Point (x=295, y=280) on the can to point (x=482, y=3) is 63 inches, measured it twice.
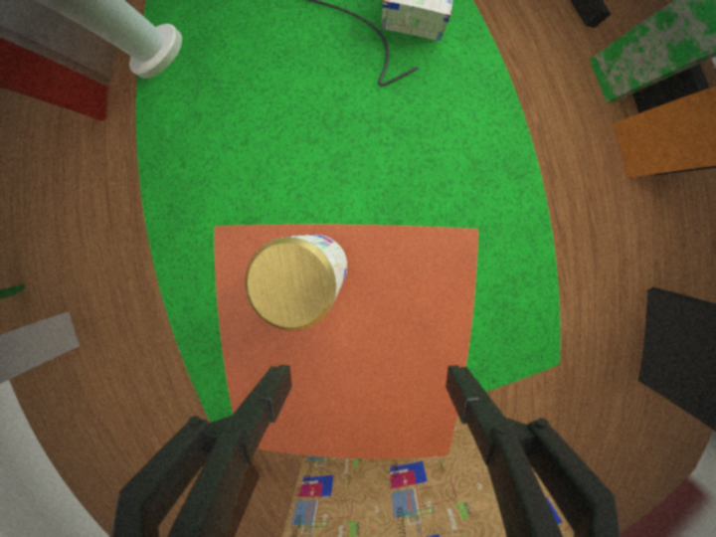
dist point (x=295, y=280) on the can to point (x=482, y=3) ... 63 inches
